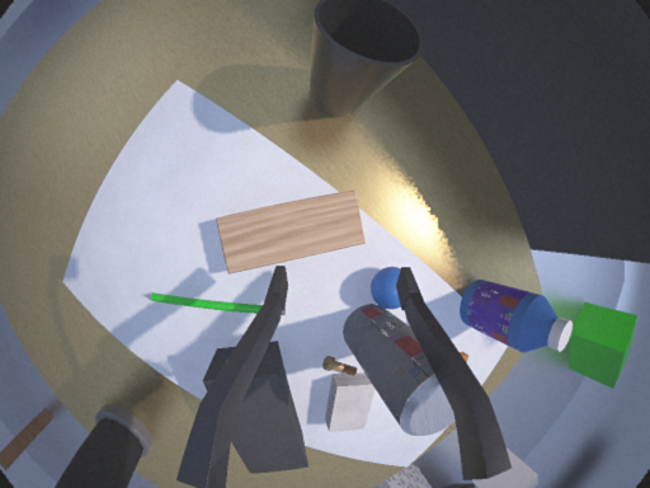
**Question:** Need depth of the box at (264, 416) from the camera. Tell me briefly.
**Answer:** Depth: 16 cm.

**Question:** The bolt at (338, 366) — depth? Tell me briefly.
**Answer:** Depth: 22 cm.

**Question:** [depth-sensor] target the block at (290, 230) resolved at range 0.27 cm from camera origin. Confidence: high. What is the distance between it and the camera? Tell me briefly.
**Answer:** That 0.27 cm doesn't fit this picture. I'd estimate 19 cm.

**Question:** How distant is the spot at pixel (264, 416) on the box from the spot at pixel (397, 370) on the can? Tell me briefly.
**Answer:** They're about 12 cm apart.

